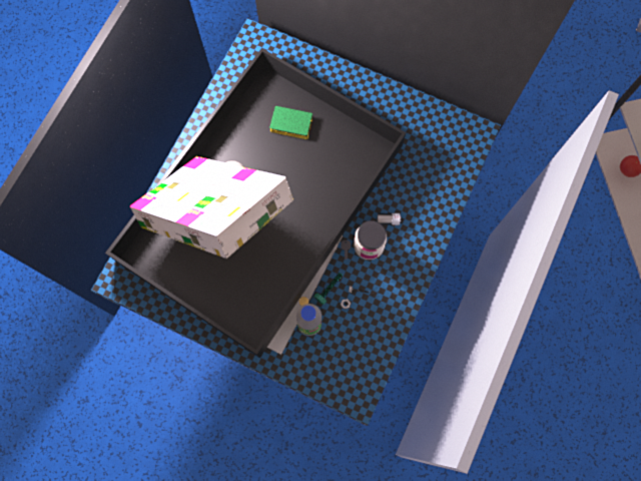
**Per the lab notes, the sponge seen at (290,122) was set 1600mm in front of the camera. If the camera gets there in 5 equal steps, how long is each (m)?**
0.32 metres

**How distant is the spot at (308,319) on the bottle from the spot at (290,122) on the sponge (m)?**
0.48 metres

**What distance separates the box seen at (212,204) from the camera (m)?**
1.36 metres

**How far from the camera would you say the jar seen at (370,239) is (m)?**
1.46 metres

